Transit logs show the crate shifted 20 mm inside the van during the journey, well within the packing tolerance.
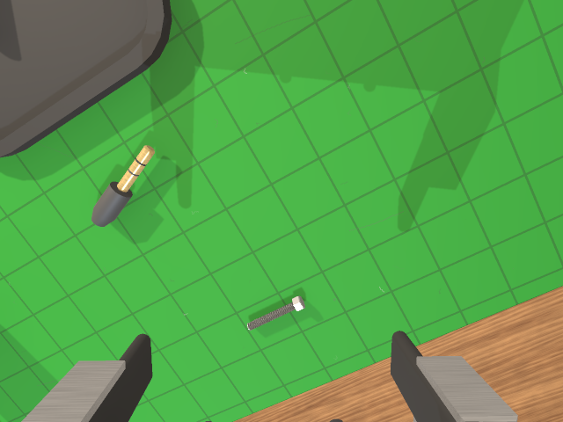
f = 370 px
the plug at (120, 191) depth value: 207 mm
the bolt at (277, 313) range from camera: 225 mm
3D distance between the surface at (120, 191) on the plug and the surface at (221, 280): 78 mm
